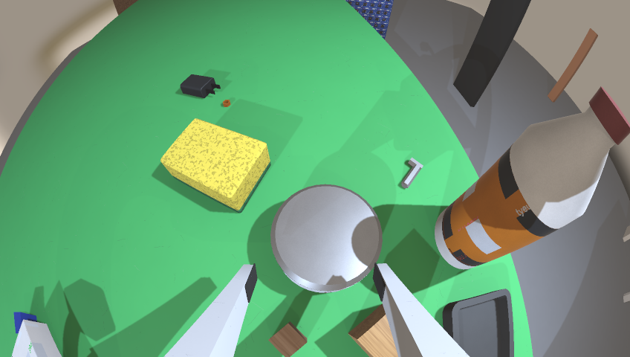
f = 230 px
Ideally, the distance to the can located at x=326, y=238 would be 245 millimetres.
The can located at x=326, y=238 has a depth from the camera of 164 millimetres.
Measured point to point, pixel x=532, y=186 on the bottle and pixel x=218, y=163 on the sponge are 232 millimetres apart.
